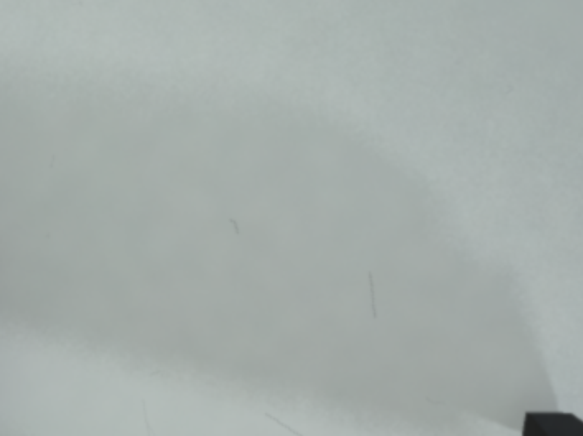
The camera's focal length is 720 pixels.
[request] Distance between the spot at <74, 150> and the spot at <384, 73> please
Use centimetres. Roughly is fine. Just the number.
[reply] 6
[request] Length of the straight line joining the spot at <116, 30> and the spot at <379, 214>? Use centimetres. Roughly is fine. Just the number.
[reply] 6
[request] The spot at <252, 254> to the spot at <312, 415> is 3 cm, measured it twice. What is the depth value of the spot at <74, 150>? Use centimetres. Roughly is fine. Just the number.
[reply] 14
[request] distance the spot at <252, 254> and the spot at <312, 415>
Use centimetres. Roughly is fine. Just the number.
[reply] 3
